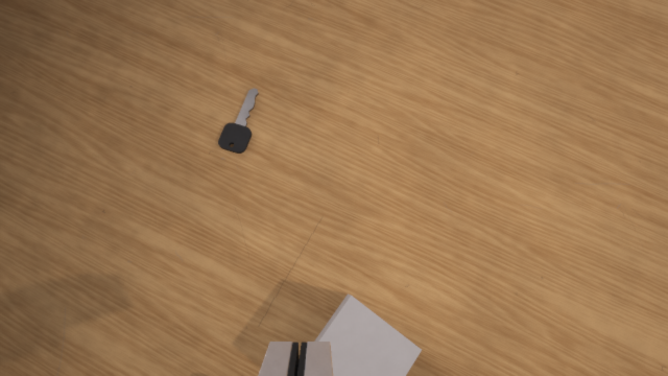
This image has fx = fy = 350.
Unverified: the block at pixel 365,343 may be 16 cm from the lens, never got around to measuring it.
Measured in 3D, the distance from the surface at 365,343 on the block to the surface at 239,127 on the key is 17.9 cm.
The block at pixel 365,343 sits 18.9 cm from the camera.
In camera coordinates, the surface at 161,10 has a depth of 30.6 cm.
